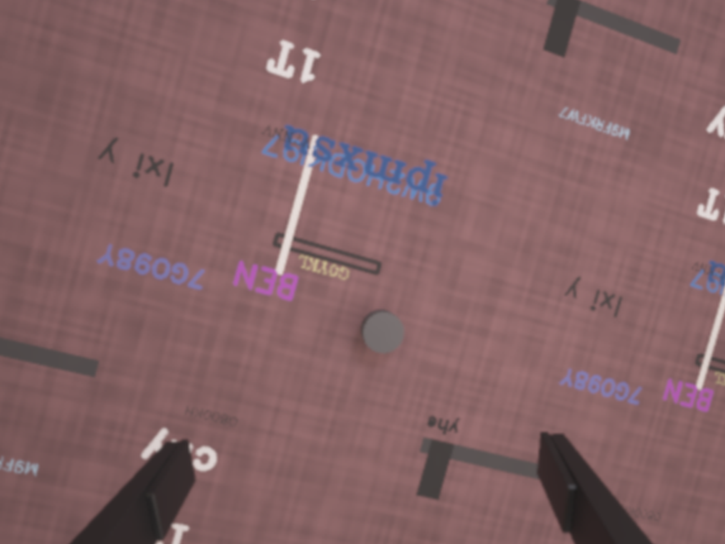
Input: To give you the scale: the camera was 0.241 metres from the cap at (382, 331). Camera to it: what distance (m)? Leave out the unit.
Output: 0.241
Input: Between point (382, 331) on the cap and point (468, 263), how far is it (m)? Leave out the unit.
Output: 0.061
